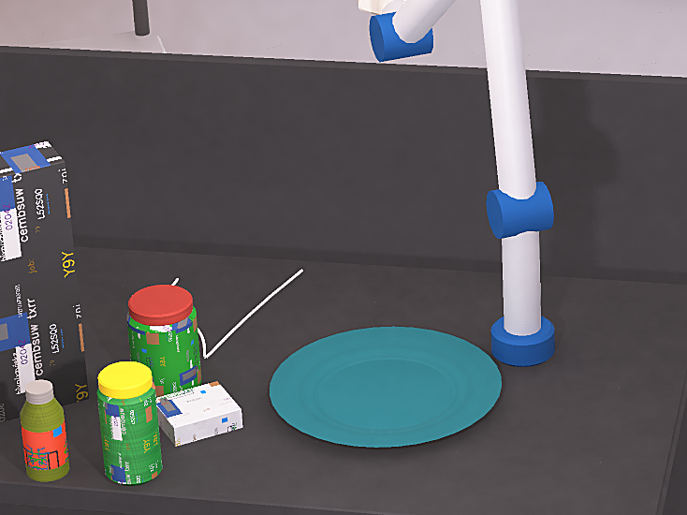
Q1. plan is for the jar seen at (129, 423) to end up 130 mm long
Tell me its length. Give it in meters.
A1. 0.14 m

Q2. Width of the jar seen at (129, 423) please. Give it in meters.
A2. 0.06 m

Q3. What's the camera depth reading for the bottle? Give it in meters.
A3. 3.14 m

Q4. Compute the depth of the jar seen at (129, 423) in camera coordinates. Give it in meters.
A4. 3.1 m

